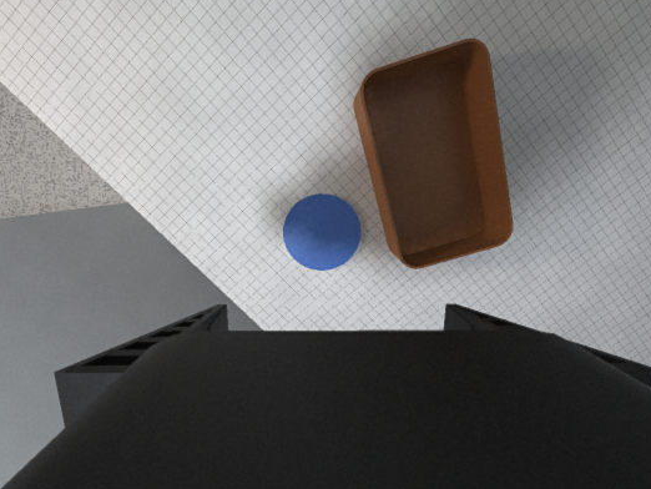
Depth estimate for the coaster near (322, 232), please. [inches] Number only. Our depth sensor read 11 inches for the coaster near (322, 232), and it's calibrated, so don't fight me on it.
11
